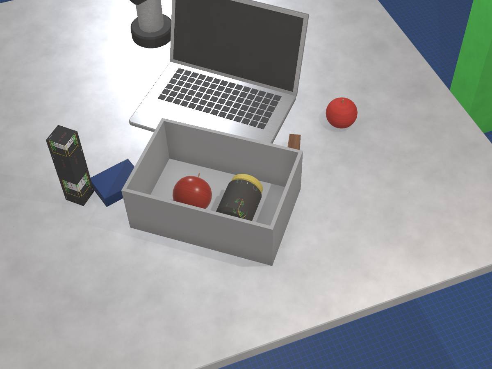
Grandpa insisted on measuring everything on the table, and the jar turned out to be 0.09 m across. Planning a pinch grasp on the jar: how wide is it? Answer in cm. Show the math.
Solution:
Real size = 9.0 cm (your figure)
There's nothing to calculate: the width is 9.0 cm.
